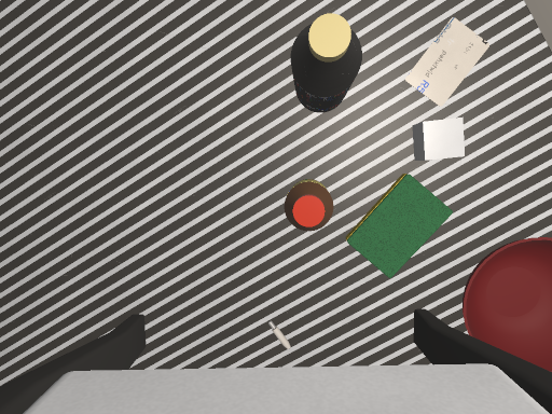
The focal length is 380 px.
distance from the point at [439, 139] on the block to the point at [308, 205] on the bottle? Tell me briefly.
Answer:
Approximately 17 centimetres.
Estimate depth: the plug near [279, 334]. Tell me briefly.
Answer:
Depth: 48.5 centimetres.
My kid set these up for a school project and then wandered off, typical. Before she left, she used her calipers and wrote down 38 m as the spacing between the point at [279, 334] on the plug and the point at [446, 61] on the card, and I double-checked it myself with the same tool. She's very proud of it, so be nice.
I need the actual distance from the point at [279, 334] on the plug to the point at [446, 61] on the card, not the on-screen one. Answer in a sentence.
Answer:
About 38.5 centimetres, going by the photo. Is 38 m a typo?
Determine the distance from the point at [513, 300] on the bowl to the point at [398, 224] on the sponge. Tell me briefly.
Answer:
17.4 centimetres
